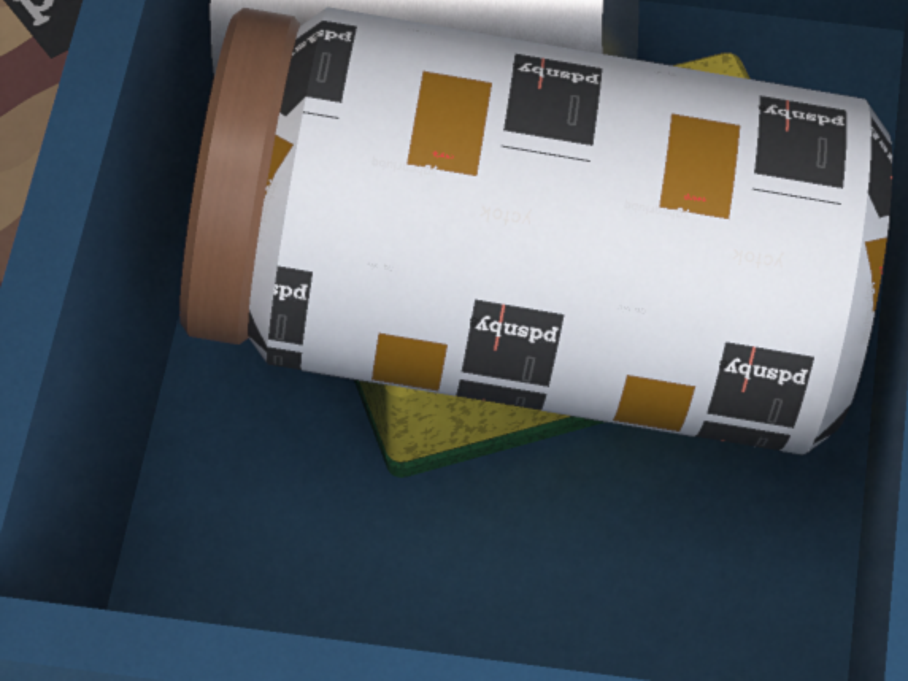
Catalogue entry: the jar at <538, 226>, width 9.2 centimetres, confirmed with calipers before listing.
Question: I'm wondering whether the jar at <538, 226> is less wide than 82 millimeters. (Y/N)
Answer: N

